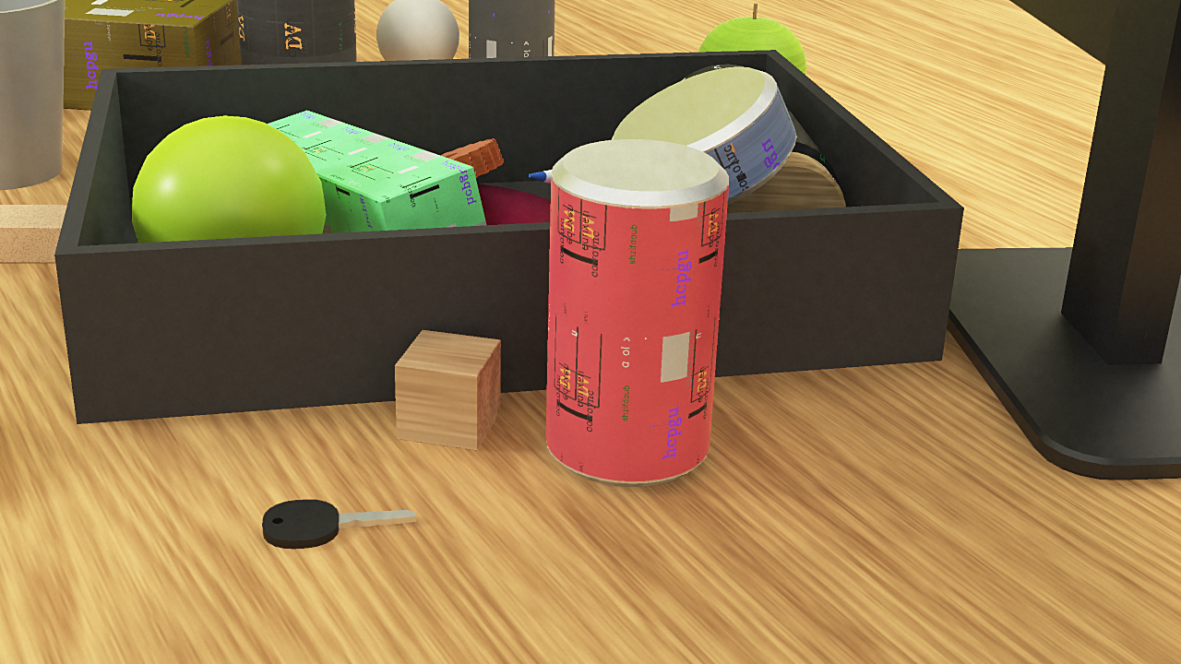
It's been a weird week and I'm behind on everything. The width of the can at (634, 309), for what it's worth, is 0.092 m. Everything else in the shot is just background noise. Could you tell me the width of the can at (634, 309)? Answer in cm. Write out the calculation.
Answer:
Real size ≈ 9.2 cm (as stated)
There's nothing to calculate: the width is 9.2 cm.
